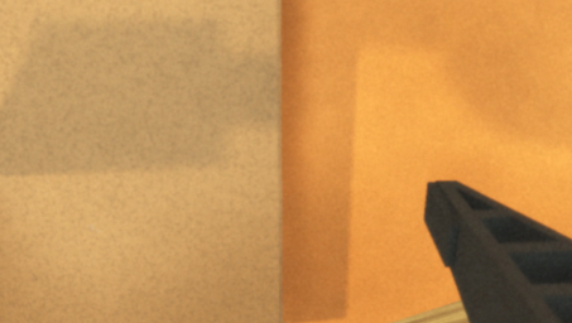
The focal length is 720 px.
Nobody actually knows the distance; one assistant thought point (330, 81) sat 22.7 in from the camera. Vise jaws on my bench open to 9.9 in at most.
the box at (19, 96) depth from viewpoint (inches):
5.5
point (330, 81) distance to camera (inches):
6.8
